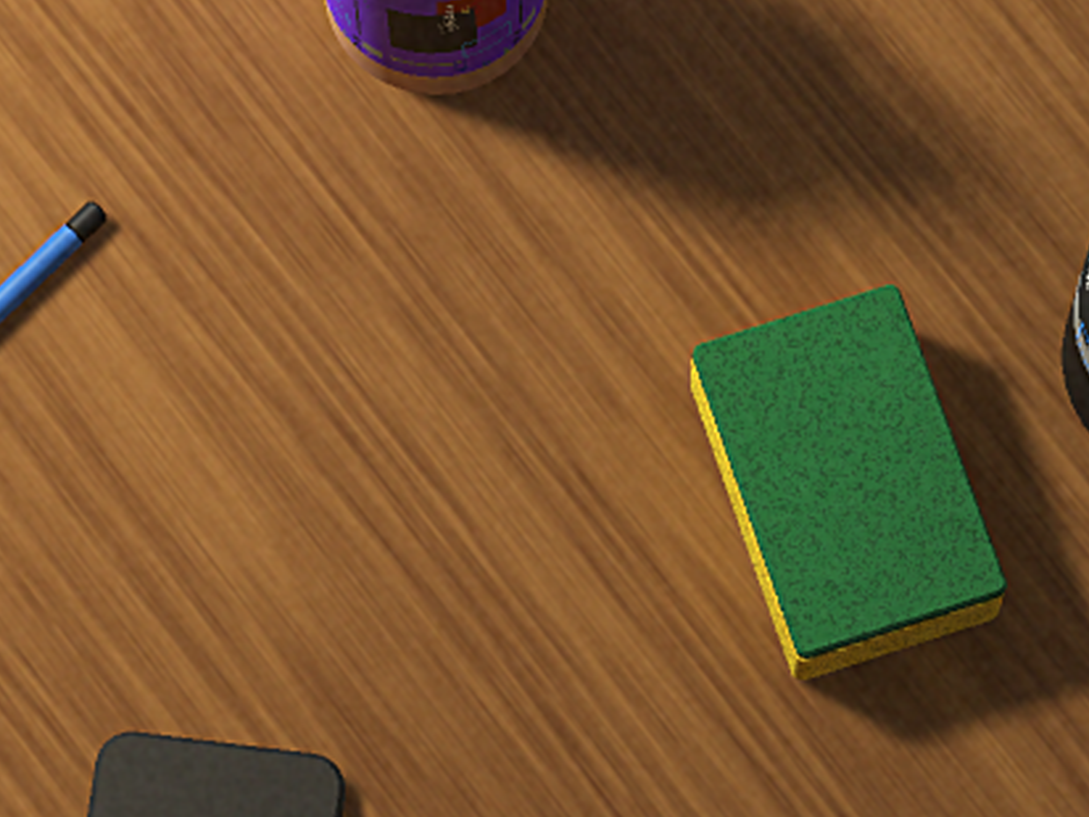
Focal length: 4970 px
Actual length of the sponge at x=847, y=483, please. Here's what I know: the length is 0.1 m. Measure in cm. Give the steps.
Physical size = 10.0 cm (your figure)
Answer: 10.0 cm
